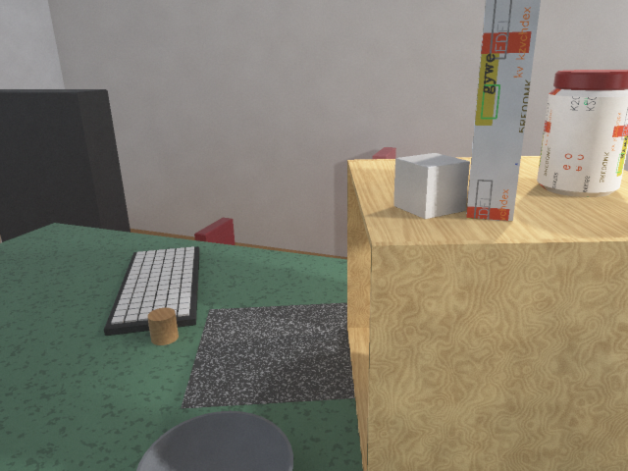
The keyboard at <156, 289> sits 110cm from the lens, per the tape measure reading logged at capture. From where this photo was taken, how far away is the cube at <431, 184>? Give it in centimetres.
52.1cm

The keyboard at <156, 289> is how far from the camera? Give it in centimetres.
110cm

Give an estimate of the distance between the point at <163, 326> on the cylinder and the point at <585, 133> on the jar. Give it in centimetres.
74.8cm

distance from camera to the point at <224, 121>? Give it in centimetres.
449.8cm

